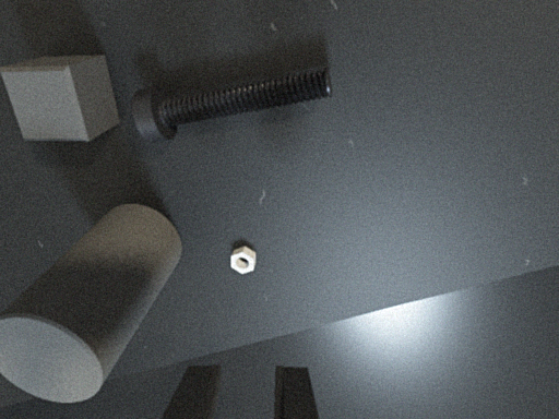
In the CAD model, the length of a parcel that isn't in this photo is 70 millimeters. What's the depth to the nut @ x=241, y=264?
~184 millimeters

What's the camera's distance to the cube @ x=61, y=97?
~135 millimeters

